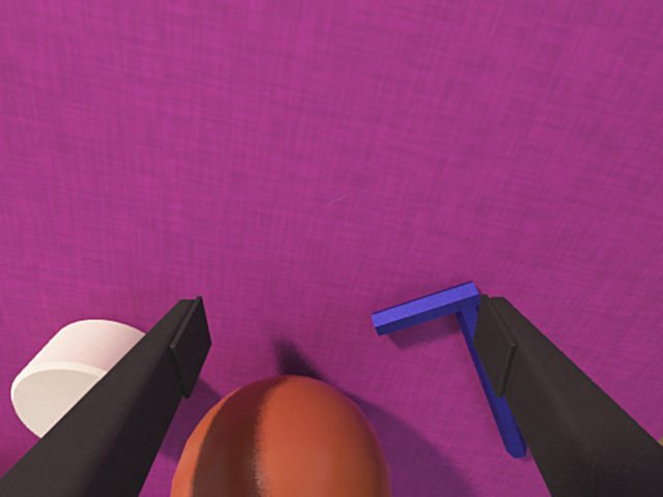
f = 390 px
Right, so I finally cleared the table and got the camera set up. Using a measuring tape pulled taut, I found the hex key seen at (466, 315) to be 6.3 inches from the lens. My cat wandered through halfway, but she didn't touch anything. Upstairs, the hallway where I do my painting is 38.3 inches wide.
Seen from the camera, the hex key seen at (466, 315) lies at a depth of 6.3 inches.
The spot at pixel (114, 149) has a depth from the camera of 5.5 inches.
